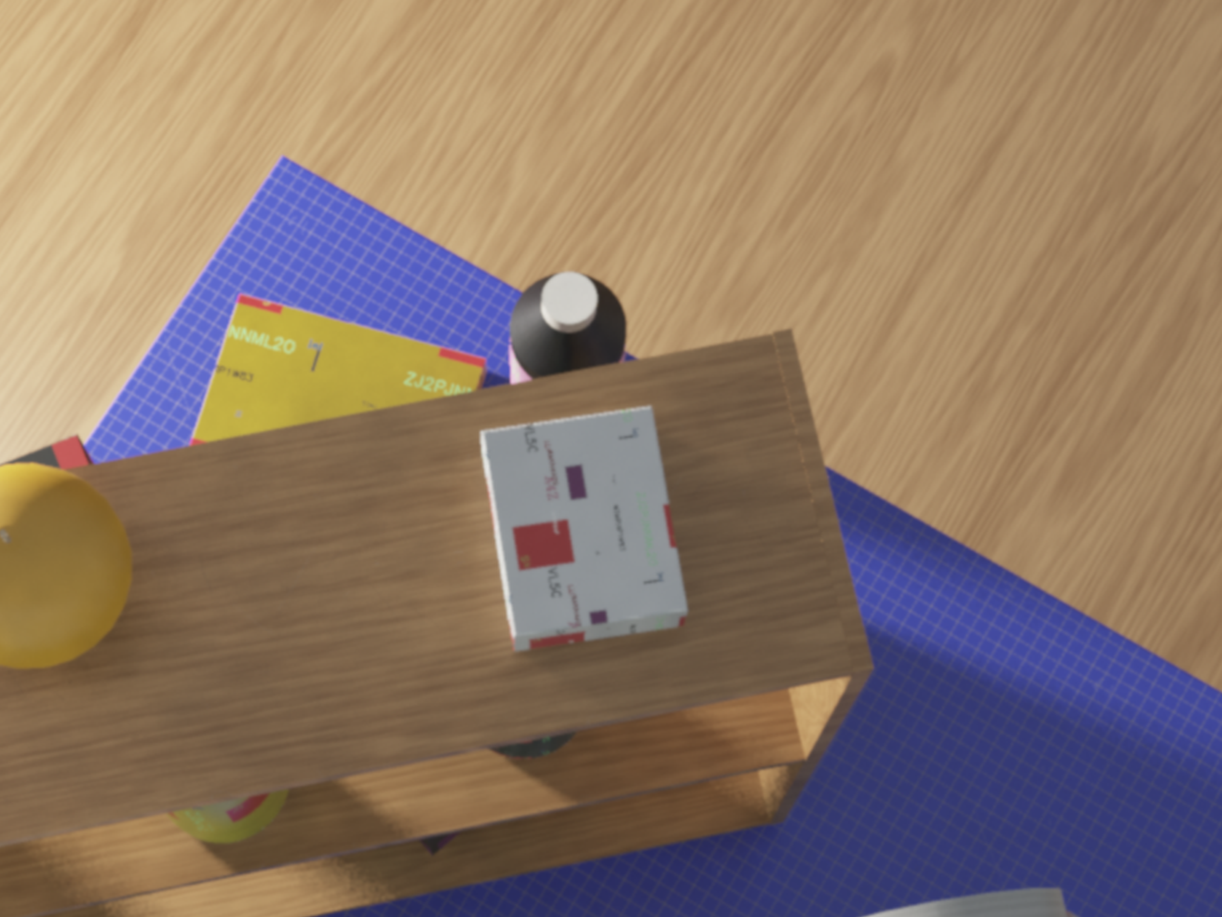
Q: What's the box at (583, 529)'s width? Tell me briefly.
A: In reality, the box at (583, 529) is 7 cm wide.
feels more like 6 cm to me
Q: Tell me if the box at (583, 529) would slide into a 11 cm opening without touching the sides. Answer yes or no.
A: Yes
